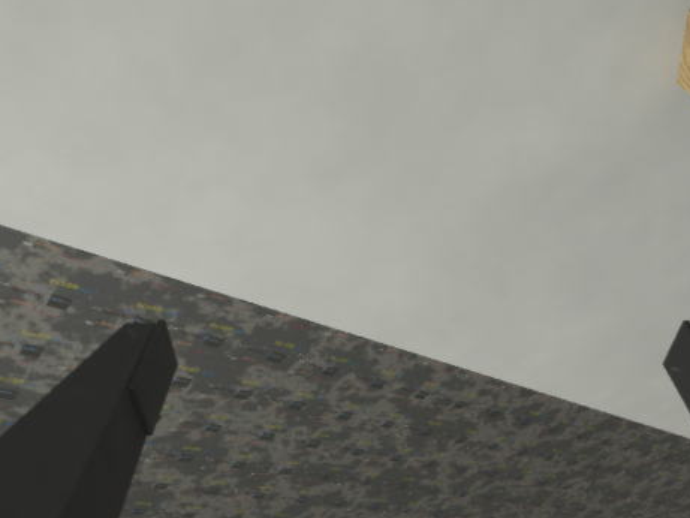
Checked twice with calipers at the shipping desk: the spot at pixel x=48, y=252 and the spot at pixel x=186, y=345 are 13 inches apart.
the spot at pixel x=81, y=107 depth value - 5 inches
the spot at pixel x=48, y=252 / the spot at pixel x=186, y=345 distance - 13 inches
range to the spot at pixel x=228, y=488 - 63 inches
